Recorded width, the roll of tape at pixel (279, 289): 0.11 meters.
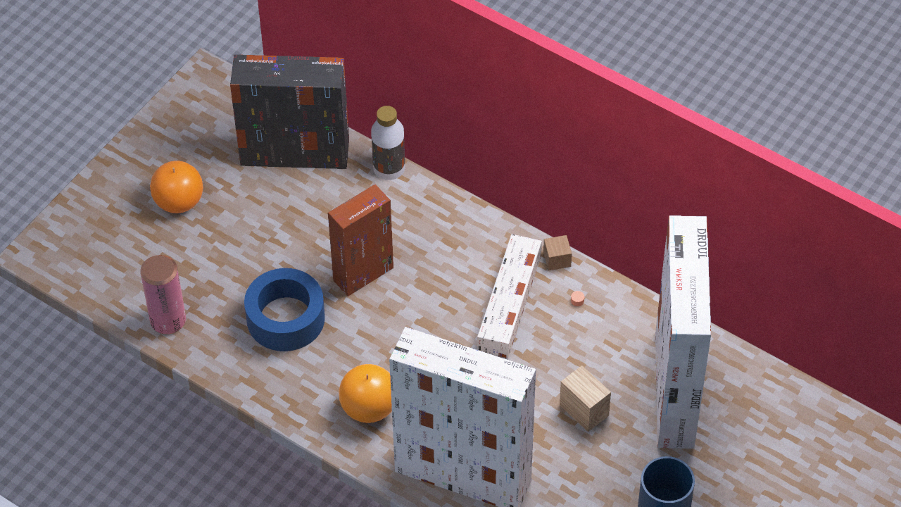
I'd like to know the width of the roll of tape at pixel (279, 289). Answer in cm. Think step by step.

Physical size = 11.0 cm (given)
Answer: 11.0 cm
